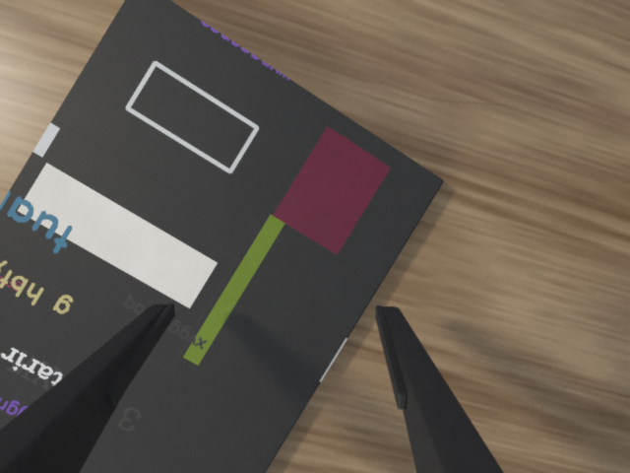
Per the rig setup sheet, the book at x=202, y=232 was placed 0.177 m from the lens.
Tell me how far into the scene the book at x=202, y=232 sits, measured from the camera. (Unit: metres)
0.177 m
